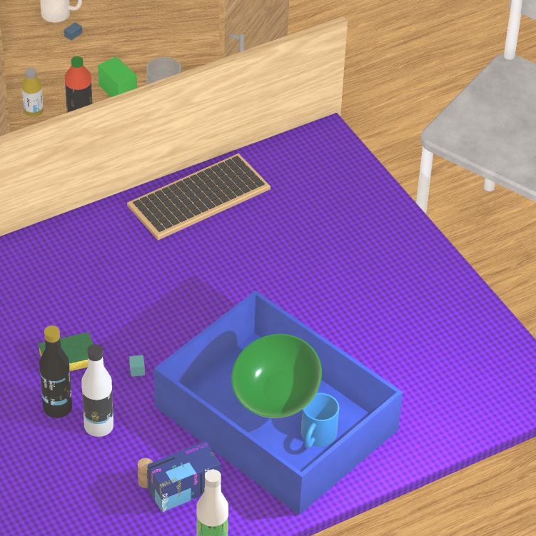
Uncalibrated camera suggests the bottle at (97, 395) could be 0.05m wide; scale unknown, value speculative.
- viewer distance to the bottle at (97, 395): 4m.
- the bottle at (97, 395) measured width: 0.06m.
